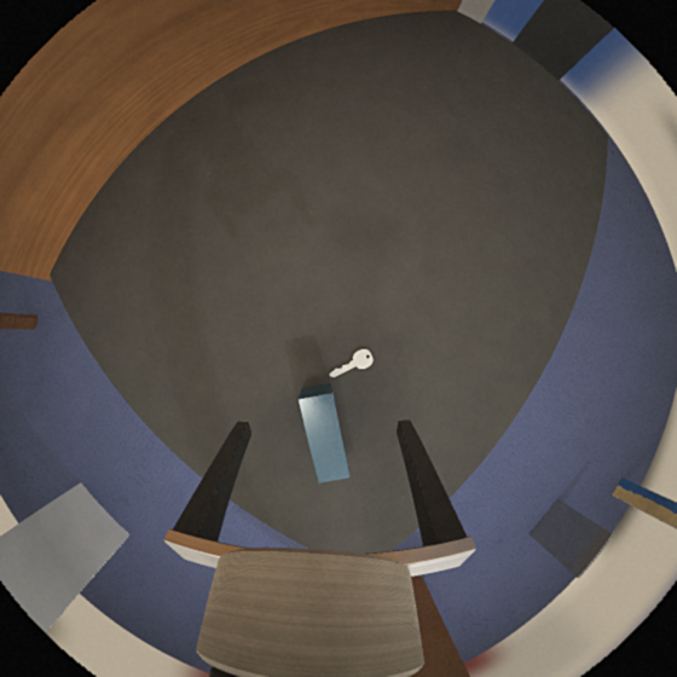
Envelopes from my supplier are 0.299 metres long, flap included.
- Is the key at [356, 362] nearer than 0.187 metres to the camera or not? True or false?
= false
